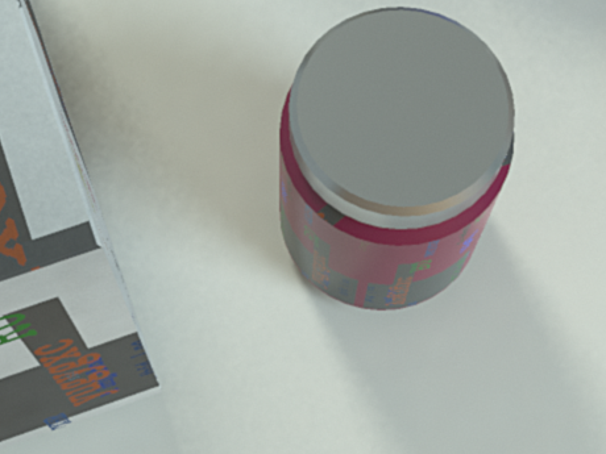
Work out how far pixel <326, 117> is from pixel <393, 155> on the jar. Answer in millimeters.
21 mm
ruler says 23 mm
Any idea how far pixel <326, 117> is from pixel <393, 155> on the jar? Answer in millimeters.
23 mm
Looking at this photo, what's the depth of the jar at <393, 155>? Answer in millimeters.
419 mm
